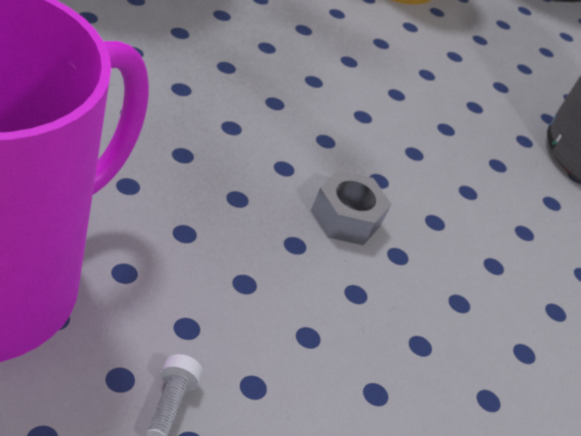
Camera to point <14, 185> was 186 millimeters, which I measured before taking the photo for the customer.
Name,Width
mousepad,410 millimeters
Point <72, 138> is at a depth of 189 millimeters.
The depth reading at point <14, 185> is 186 millimeters.
